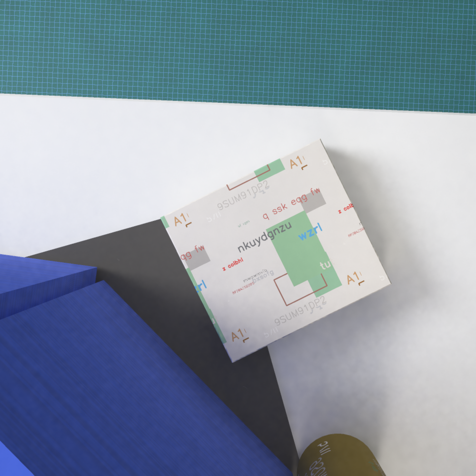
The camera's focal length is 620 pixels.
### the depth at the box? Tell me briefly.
Somewhere near 43.5cm.

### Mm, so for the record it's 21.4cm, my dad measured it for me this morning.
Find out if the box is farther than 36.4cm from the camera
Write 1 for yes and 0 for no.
0

